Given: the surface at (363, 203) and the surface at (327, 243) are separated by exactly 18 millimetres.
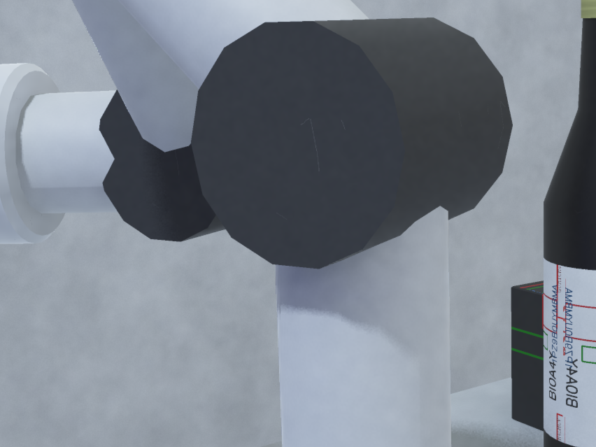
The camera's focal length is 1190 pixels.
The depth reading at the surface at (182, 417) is 1190 millimetres.
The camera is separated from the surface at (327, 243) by 361 millimetres.
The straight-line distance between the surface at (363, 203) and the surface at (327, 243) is 18 millimetres.
